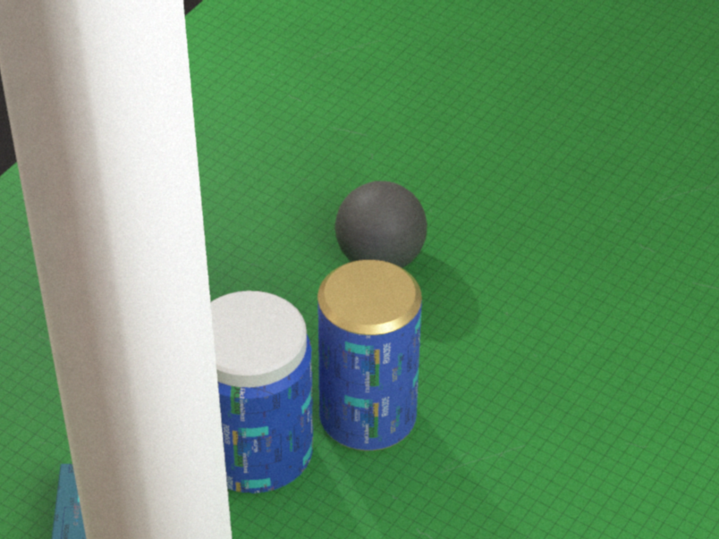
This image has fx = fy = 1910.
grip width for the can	6.5 centimeters
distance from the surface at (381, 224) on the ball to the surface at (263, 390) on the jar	21.4 centimeters
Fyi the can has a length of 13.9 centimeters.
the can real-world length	13.9 centimeters
